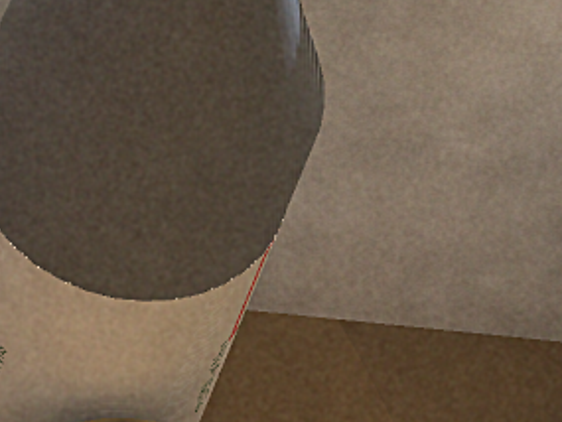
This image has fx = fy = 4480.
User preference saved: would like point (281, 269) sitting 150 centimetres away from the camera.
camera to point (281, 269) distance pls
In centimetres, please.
Around 118.7 centimetres.
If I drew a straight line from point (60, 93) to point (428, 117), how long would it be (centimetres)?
Around 17.2 centimetres.
